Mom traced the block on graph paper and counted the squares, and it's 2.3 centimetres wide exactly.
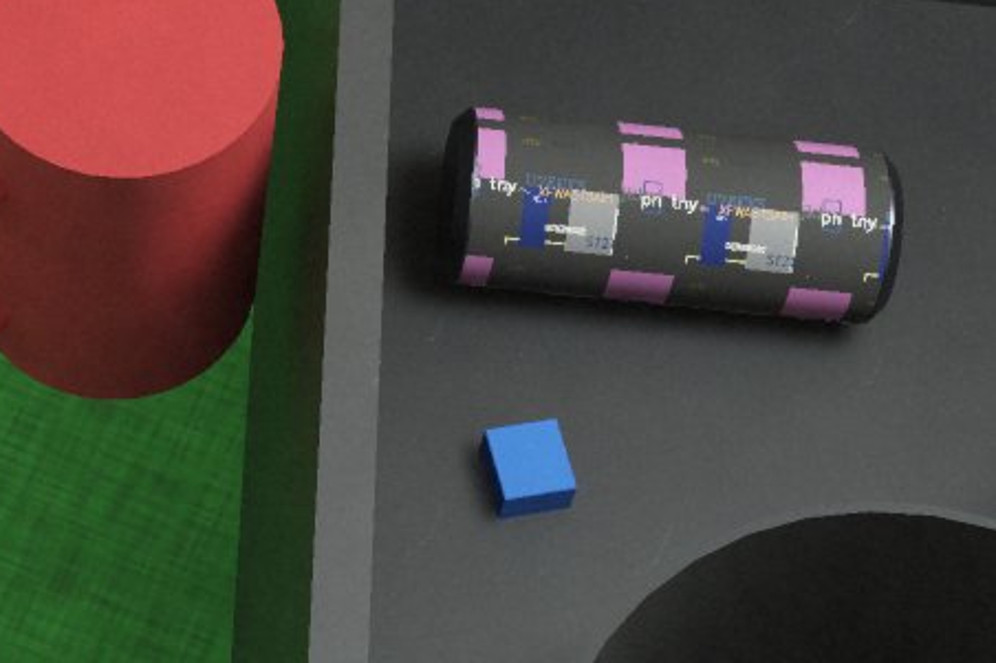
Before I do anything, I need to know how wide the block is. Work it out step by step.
True span = 2.3 cm (from the question)
No estimate is needed, so the answer is 2.3 cm.
